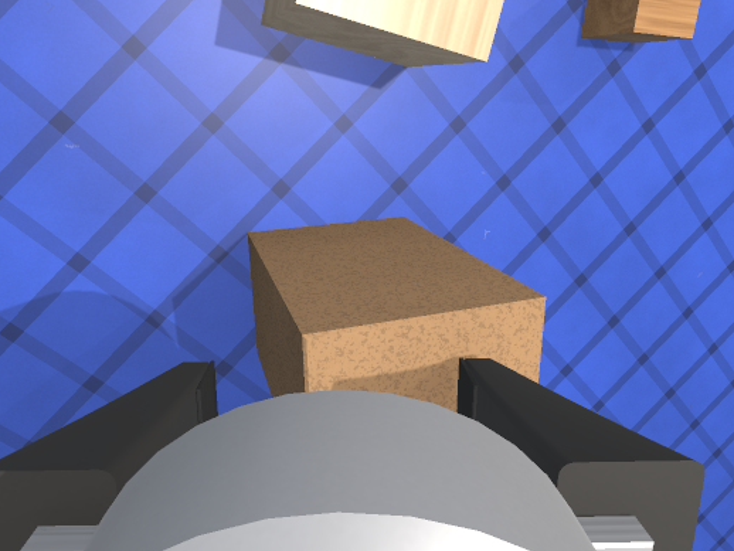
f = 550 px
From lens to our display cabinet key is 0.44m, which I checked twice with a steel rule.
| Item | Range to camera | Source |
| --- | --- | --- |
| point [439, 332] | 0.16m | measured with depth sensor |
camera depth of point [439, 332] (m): 0.16
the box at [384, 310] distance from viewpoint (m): 0.16
